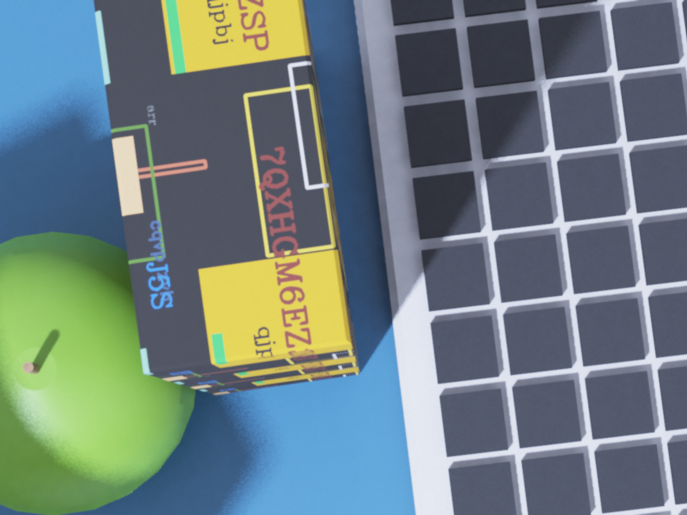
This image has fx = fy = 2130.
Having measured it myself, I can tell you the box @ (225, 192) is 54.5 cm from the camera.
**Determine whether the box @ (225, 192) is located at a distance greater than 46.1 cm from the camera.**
yes

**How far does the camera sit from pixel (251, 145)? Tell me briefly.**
The depth is 54.6 cm.

